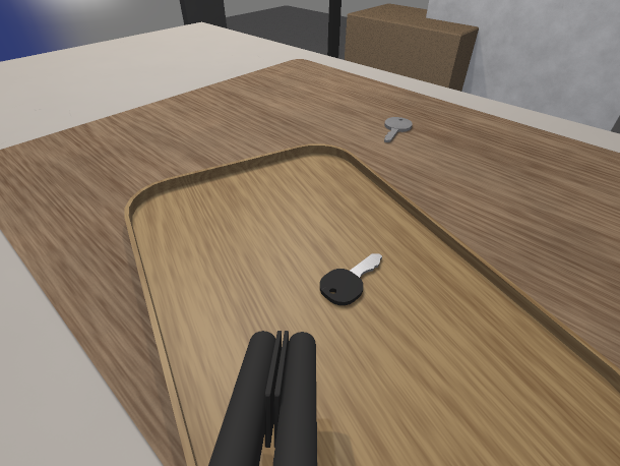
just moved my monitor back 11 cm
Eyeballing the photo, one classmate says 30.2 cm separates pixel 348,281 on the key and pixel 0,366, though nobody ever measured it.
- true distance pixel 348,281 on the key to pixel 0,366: 17.5 cm.
